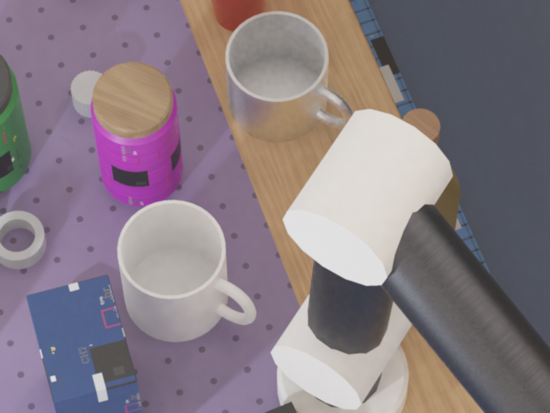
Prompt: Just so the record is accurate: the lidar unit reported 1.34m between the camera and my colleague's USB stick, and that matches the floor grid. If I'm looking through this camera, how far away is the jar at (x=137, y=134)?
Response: 1.96m

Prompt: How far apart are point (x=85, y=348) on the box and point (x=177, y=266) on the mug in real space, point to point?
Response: 0.23m

